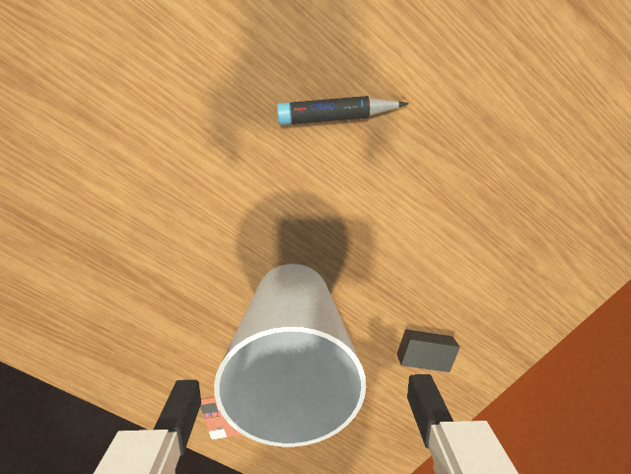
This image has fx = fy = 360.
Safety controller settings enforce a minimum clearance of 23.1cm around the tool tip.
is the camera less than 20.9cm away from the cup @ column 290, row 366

No.

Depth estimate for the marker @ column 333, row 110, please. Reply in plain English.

The range from the camera to the marker @ column 333, row 110 is 25.5cm.

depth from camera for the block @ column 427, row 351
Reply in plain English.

The block @ column 427, row 351 sits 33.2cm from the camera.

